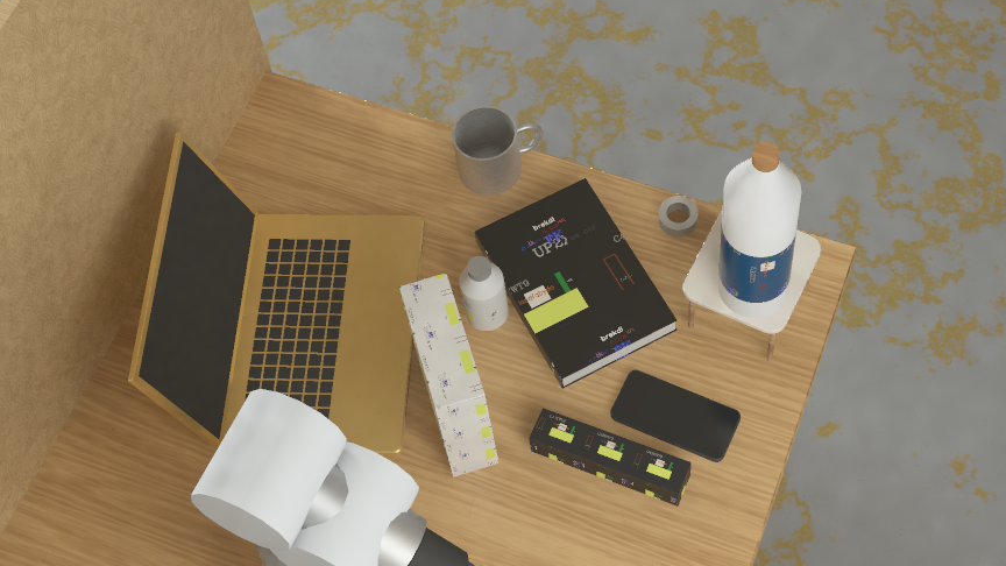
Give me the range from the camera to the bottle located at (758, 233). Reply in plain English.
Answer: Seen from the camera, the bottle located at (758, 233) lies at a depth of 6.4 feet.
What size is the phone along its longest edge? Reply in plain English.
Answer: The span of the phone along its longest direction is 0.5 feet.
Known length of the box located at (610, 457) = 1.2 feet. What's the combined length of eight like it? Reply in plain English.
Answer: Going by the figure you gave, it's 9.6 feet.
